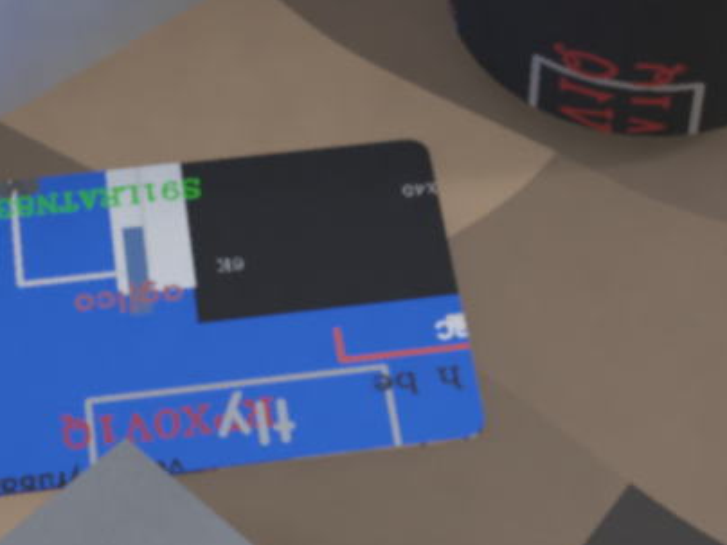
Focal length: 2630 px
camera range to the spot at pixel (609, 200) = 0.388 meters
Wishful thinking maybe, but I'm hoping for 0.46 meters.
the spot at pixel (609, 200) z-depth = 0.388 meters
